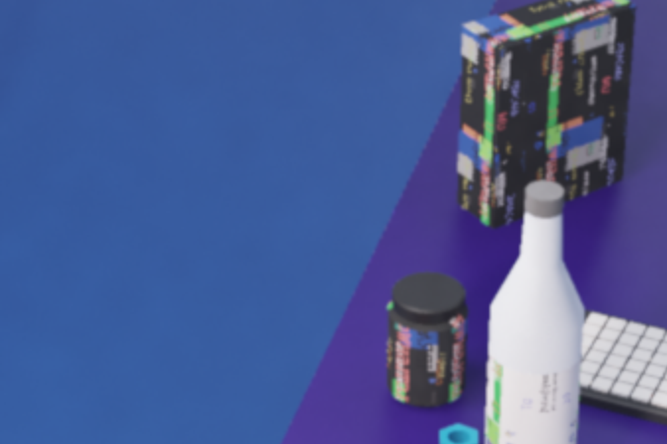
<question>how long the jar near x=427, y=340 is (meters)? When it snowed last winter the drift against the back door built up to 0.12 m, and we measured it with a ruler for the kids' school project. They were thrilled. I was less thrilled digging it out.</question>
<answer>Approximately 0.12 m.</answer>
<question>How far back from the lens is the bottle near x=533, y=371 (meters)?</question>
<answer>Approximately 1.93 m.</answer>
